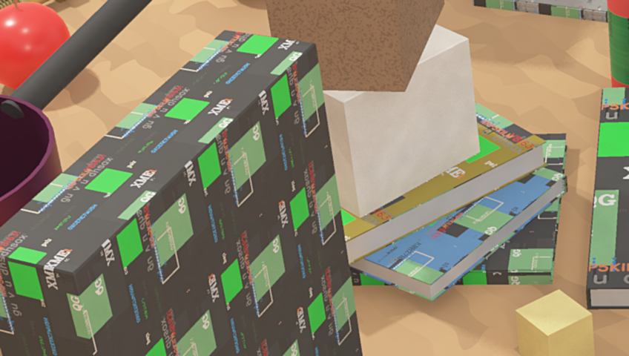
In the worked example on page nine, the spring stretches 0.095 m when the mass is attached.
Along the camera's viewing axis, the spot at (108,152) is 0.777 m out.
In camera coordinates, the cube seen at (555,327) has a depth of 1.034 m.
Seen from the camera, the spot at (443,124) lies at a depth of 1.15 m.
